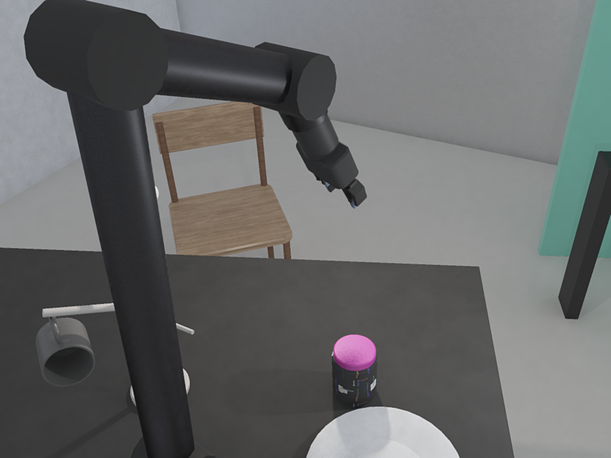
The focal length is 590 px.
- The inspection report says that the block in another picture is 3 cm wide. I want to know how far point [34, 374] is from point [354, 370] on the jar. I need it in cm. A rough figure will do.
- roughly 65 cm
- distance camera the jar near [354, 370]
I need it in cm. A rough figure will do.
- roughly 104 cm
